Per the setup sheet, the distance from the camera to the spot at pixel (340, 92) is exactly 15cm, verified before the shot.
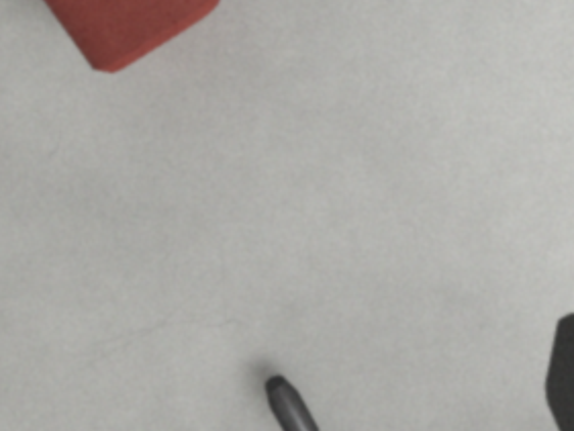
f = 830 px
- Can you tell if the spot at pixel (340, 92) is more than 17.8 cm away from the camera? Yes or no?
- no
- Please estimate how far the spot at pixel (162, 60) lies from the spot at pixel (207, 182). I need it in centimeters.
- approximately 2.5 cm
